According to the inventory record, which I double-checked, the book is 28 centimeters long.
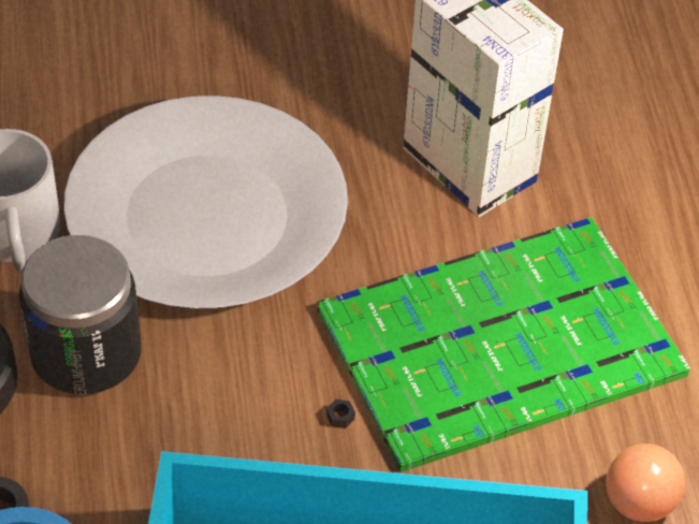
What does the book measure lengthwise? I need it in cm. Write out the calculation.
Actual span: about 28.0 cm (given)
There's nothing to calculate: the length is 28.0 cm.
